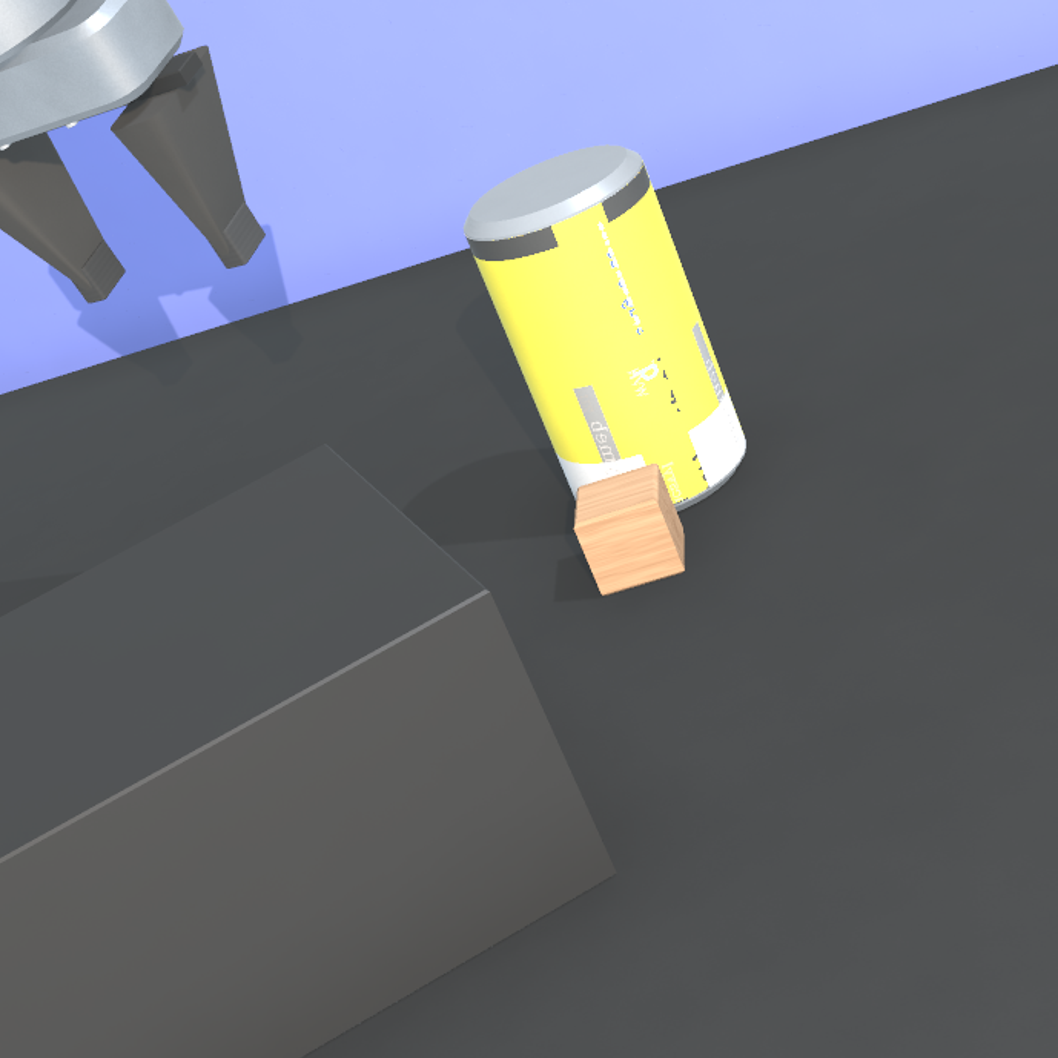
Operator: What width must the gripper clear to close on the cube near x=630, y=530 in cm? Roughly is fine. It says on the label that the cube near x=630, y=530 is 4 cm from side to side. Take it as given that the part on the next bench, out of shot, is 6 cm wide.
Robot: It's 4 cm.
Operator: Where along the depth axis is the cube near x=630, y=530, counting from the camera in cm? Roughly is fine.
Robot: The depth is 72 cm.
